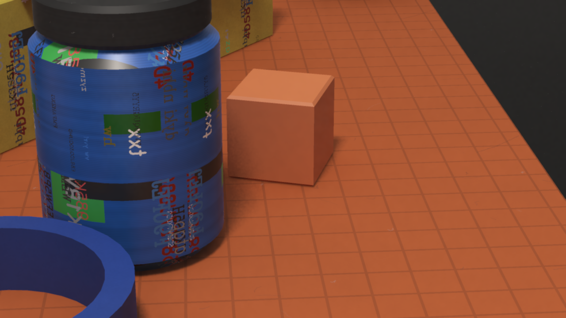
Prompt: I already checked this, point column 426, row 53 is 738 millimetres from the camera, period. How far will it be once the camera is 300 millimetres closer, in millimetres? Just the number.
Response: 438

